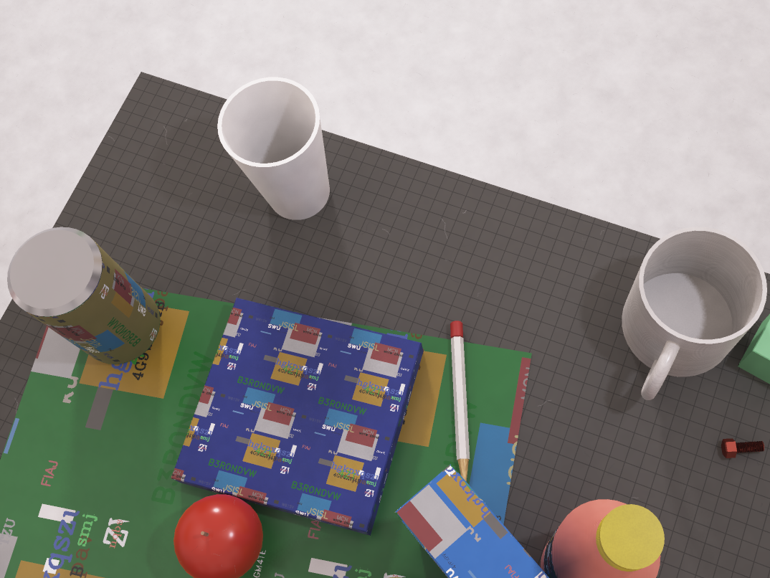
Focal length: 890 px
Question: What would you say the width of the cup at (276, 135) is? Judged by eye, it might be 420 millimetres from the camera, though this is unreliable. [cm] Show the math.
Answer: Distance from the camera ~ 65.8 cm
Endpoints: (247, 175), (319, 117)
Size in pixels = sqrt((319 - 247)**2 + (175 - 117)**2) = 92 px
Physical size = distance from the camera * size in pixels / focal length = 65.8 * 92 / 890 = 6.8 cm
